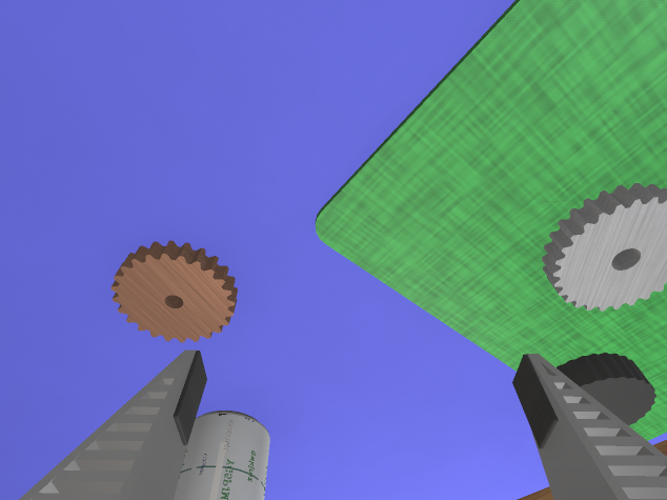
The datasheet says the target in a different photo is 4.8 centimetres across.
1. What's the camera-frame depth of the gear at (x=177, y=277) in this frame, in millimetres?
182
